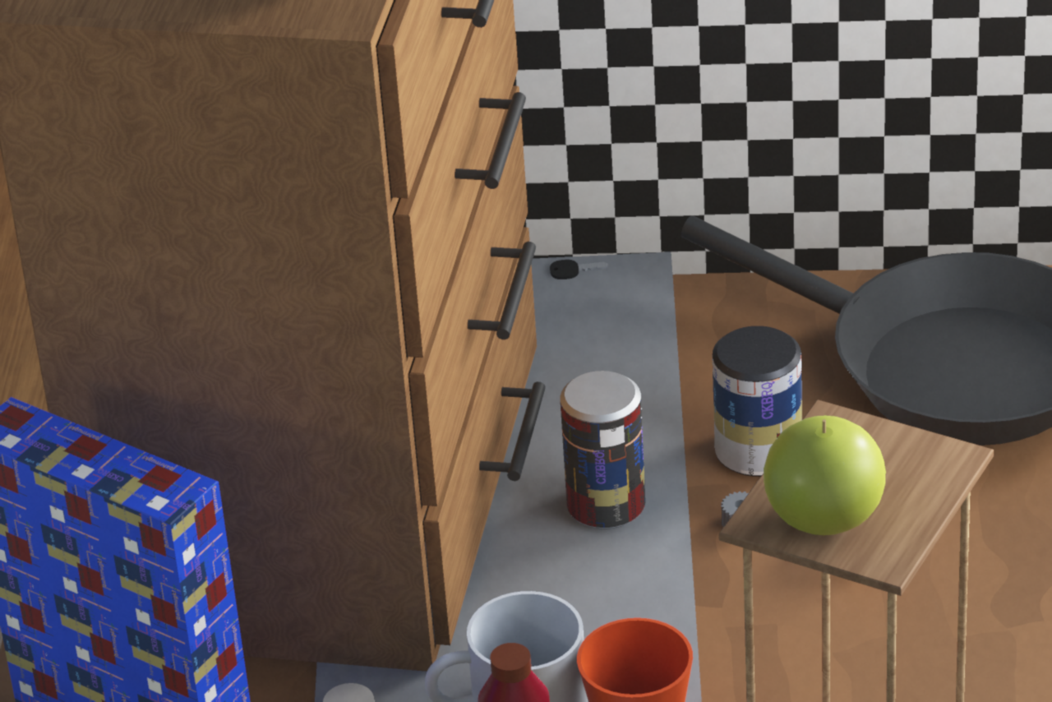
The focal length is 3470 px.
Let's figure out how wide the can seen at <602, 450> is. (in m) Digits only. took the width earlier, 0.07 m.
0.07

